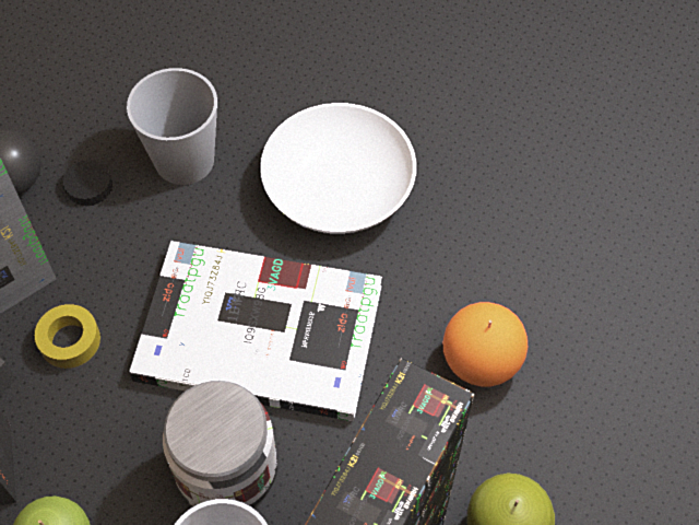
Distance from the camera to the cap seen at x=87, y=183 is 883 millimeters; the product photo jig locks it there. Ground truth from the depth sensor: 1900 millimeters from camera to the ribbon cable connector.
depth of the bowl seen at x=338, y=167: 898 millimeters
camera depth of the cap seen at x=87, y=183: 883 millimeters
